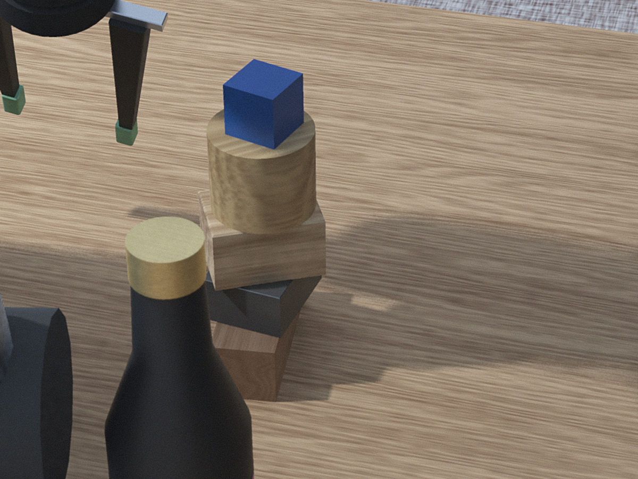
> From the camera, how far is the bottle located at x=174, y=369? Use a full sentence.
The depth at the bottle located at x=174, y=369 is 71.4 centimeters.
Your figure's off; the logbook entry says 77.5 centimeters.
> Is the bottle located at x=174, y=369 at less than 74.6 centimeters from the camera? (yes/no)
No.
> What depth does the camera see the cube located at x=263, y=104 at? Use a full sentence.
Seen from the camera, the cube located at x=263, y=104 lies at a depth of 97.6 centimeters.
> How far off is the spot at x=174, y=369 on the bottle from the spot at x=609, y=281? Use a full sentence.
A straight line from the spot at x=174, y=369 on the bottle to the spot at x=609, y=281 would be 44.2 centimeters long.
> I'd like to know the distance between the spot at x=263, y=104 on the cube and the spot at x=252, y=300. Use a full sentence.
A string stretched from the spot at x=263, y=104 on the cube to the spot at x=252, y=300 would measure 12.3 centimeters.
